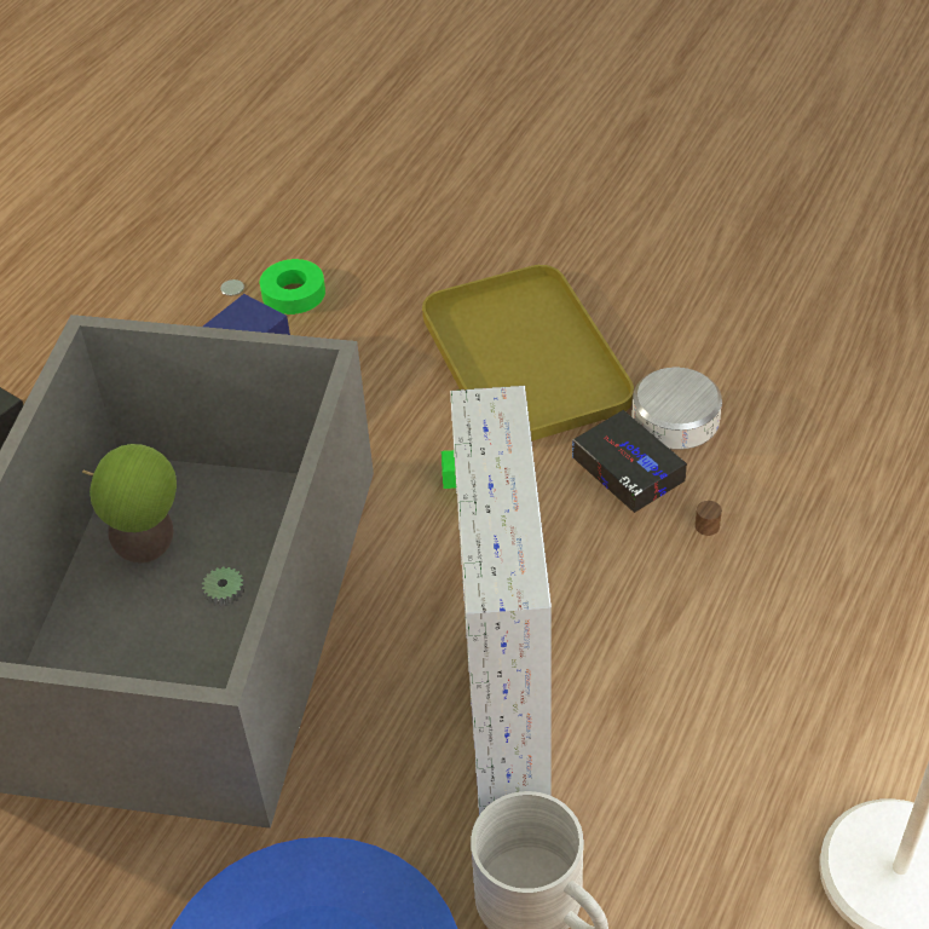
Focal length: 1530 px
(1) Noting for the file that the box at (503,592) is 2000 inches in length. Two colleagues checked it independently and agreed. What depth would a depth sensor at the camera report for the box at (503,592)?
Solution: 38.6 inches.
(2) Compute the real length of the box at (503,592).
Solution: About 11.6 inches, going by the photo. Is 2000 inches a typo?
